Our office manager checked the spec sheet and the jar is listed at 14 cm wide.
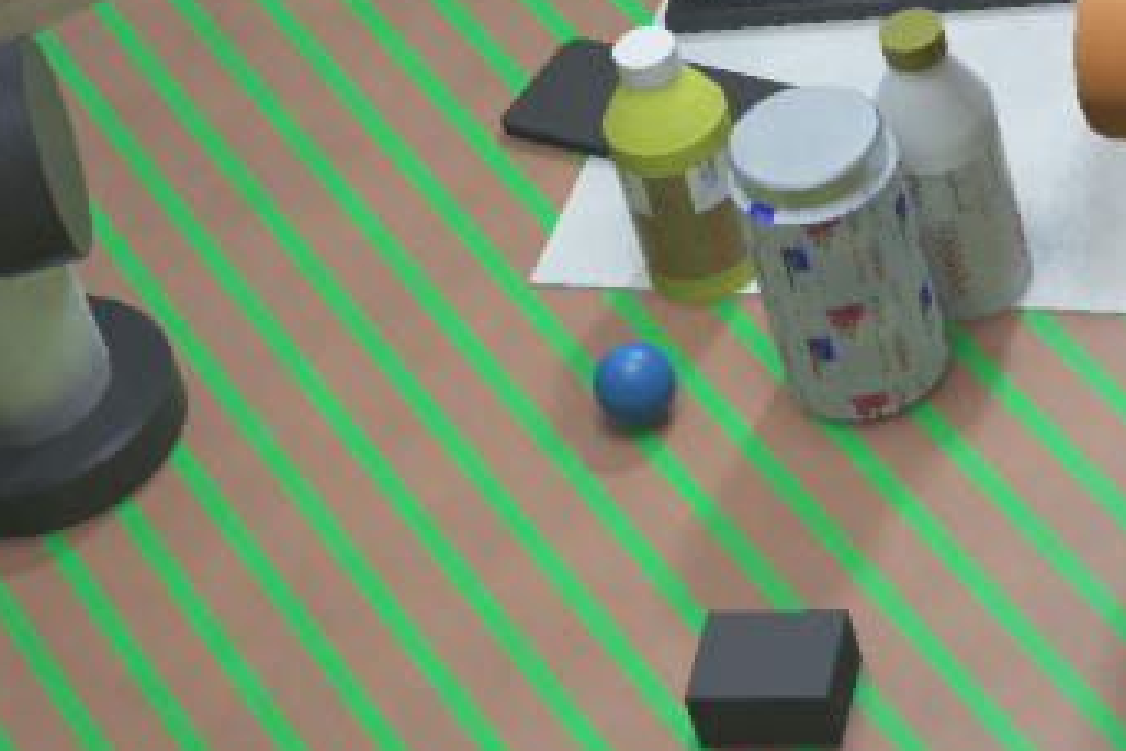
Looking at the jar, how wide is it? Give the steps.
Physical size ≈ 14.0 cm (as stated)
So the width is 14.0 cm.
